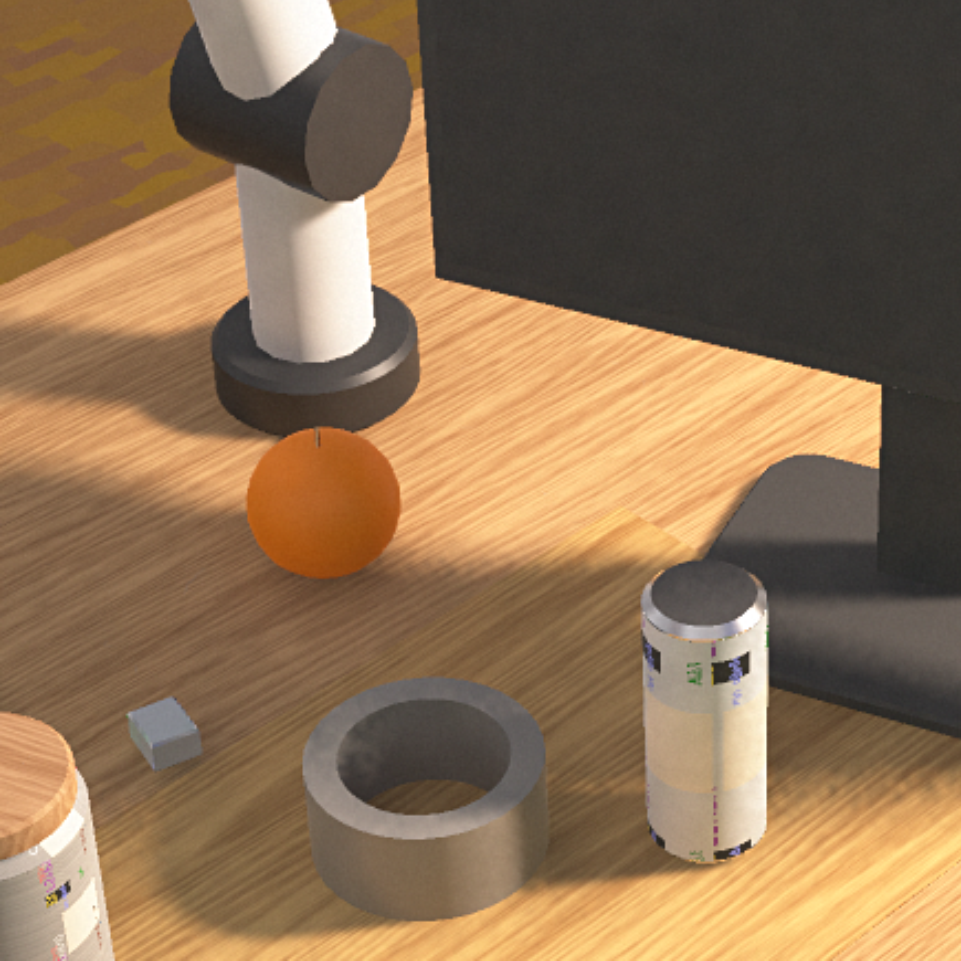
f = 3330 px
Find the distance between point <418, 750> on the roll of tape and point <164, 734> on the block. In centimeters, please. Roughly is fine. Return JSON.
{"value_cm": 12}
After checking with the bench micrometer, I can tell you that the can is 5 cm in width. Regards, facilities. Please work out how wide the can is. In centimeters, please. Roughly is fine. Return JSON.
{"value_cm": 5}
